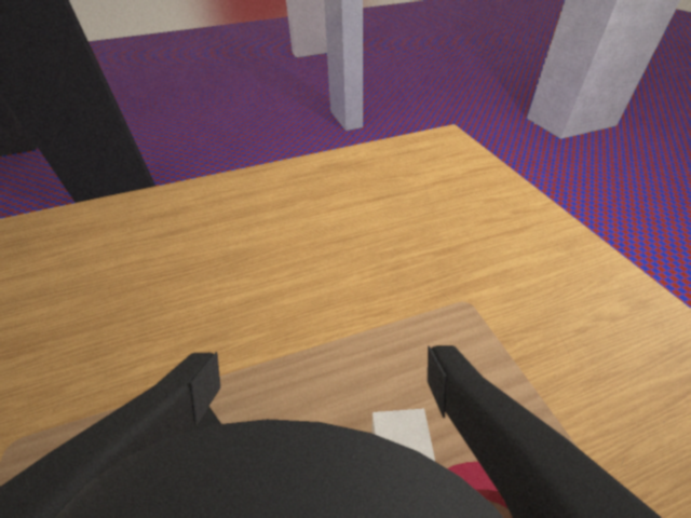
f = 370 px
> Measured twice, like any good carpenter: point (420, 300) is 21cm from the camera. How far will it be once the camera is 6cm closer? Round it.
15cm.
